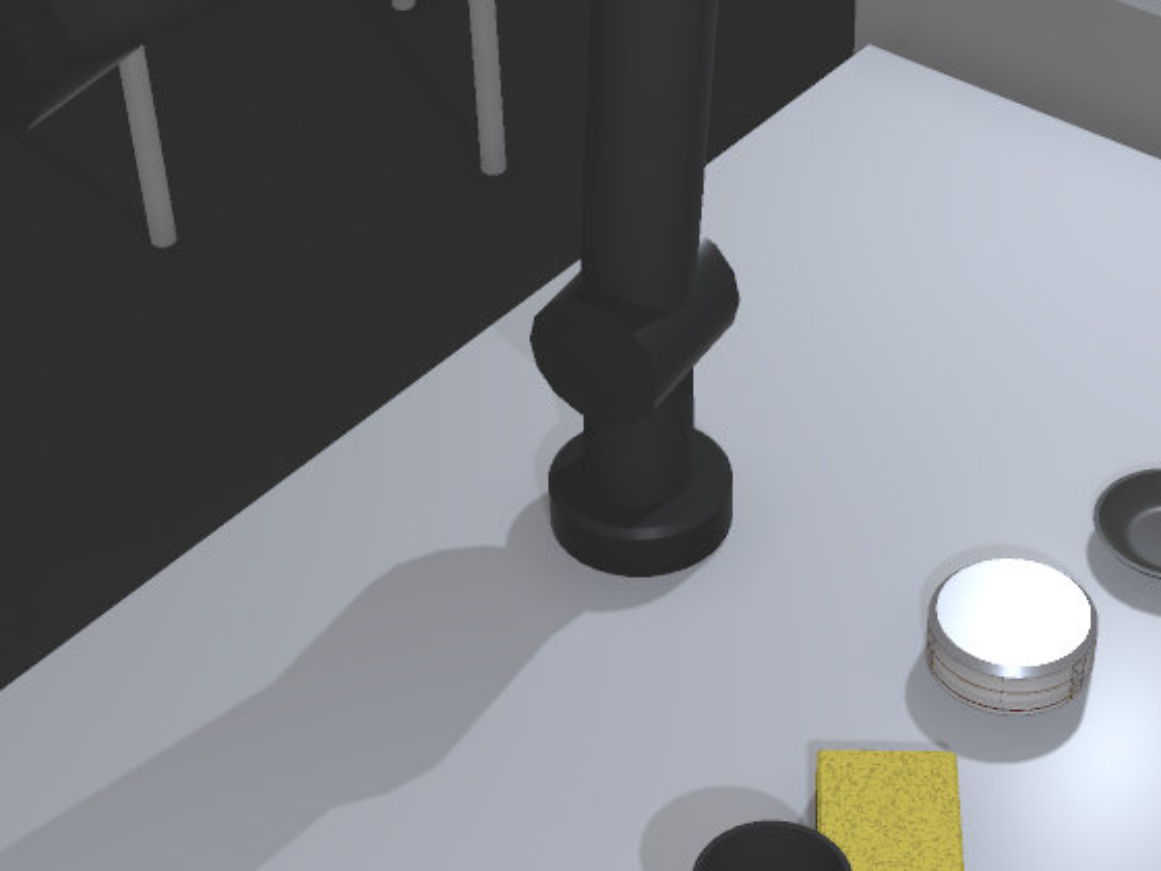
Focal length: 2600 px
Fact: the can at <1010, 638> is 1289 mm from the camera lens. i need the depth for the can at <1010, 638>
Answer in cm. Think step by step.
Depth = 128.9 cm (from the question)
No estimate is needed, so the answer is 128.9 cm.
